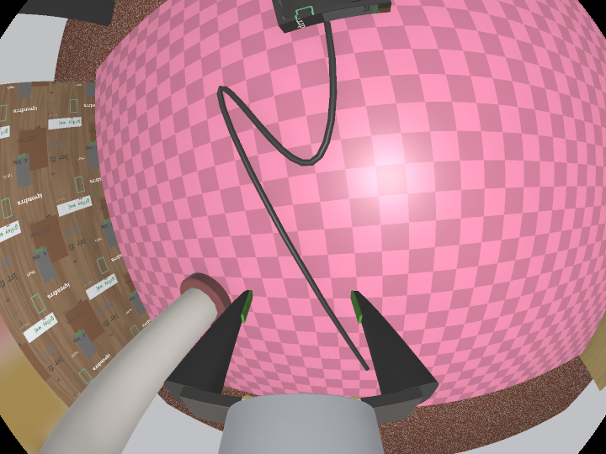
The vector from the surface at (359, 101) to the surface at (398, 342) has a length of 19.5 cm.
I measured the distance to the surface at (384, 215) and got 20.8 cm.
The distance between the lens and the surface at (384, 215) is 20.8 cm.
